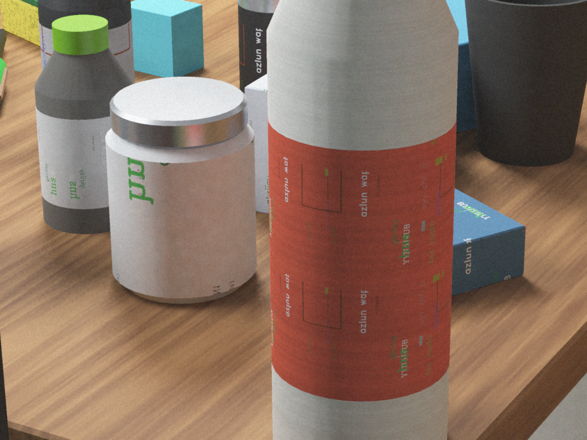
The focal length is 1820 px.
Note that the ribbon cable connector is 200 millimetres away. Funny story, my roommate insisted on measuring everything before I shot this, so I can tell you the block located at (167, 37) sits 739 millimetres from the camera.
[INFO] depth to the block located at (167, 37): 739 millimetres
